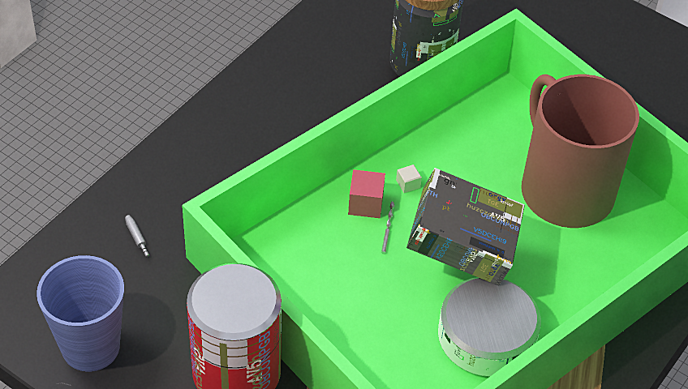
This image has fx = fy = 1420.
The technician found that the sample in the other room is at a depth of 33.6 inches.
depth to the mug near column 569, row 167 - 48.9 inches
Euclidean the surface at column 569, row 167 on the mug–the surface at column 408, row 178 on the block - 6.1 inches
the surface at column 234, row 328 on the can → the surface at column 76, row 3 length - 71.4 inches
